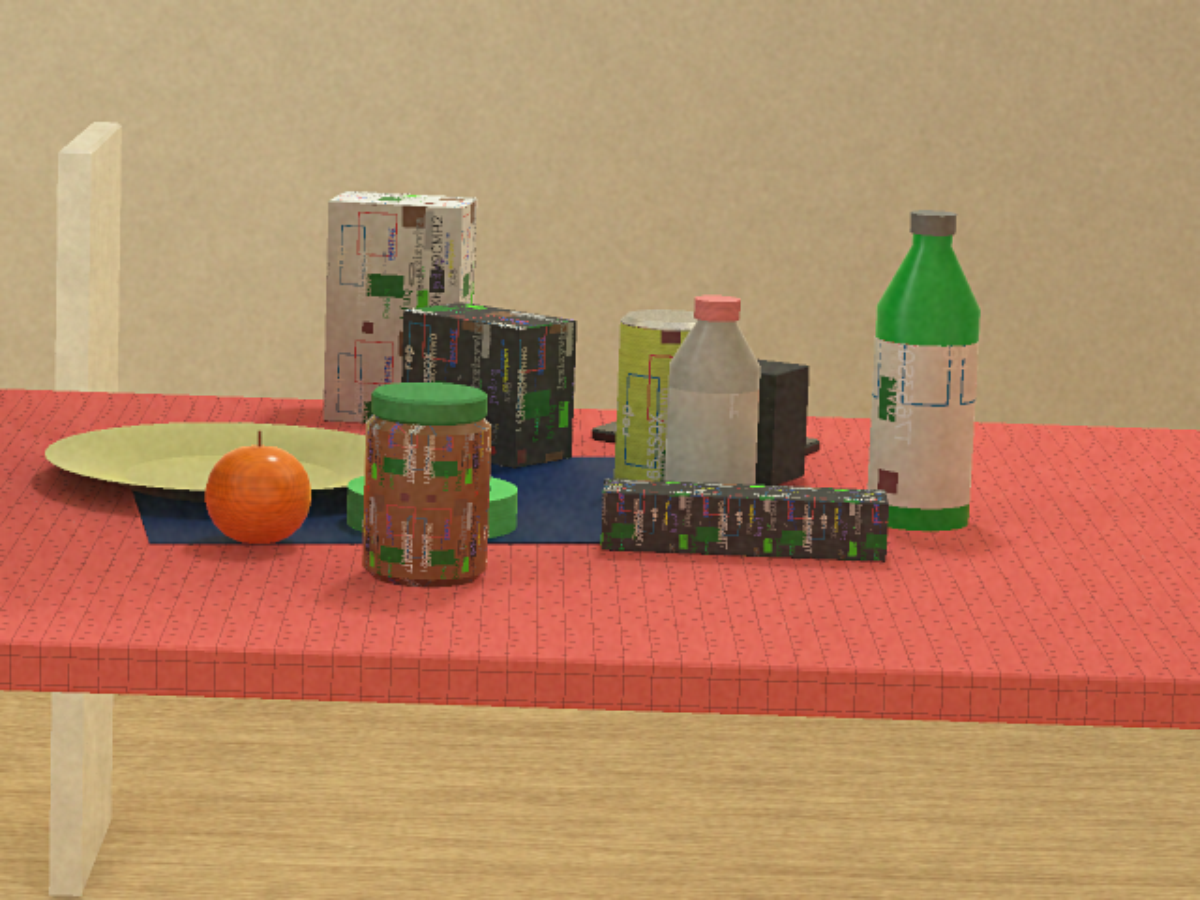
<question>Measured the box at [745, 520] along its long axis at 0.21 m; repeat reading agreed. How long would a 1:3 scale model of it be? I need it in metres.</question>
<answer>0.07 m.</answer>
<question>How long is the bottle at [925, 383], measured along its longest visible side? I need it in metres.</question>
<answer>Roughly 0.25 m.</answer>
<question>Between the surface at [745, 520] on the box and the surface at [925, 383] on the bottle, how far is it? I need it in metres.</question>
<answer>Roughly 0.21 m.</answer>
